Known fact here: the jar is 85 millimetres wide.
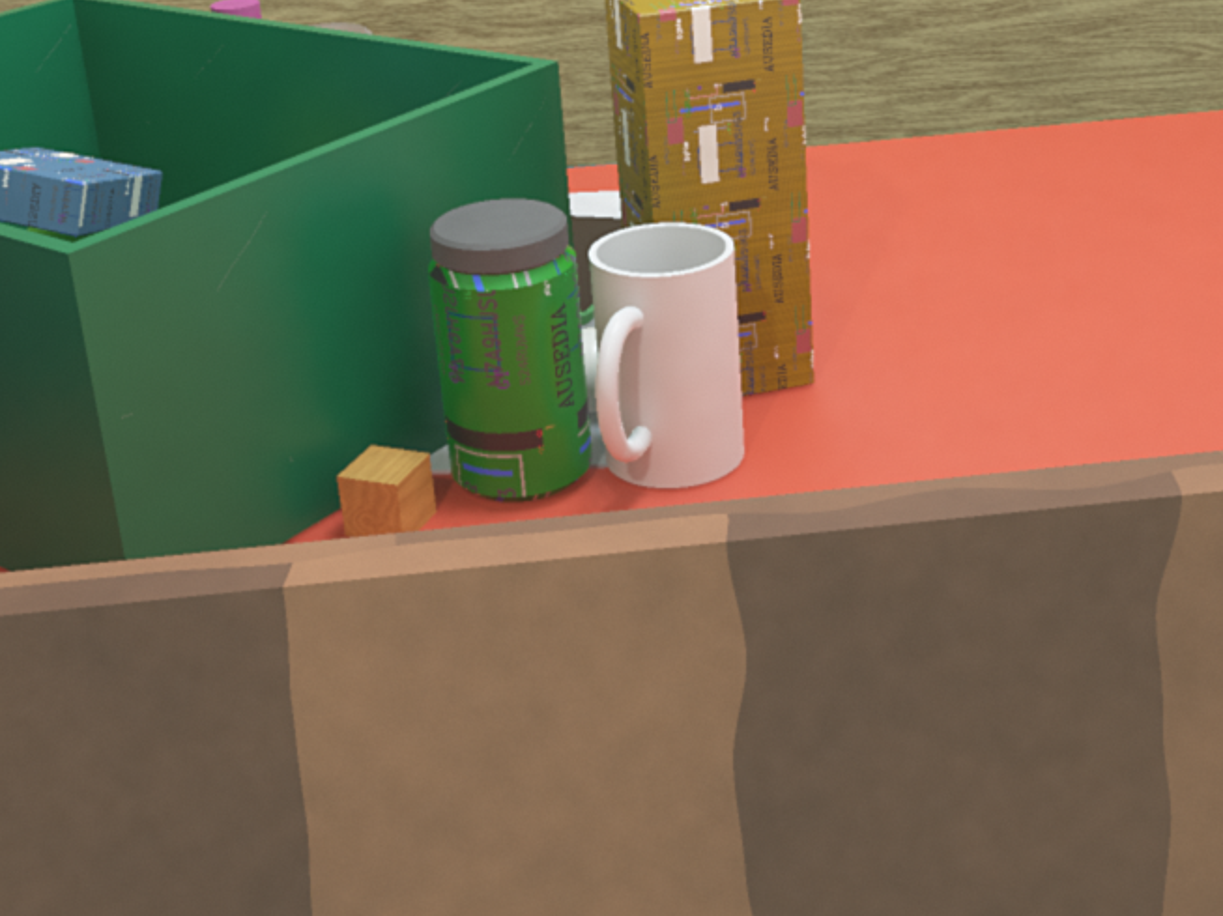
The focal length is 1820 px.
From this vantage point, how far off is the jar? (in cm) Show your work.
True size ~ 8.5 cm, as given
Edges: (437, 358), (582, 342)
Size in pixels = sqrt((582 - 437)**2 + (358 - 342)**2) = 146 px
Depth = focal length * true size / size in pixels = 1820 * 8.5 / 146 = 106.0 cm
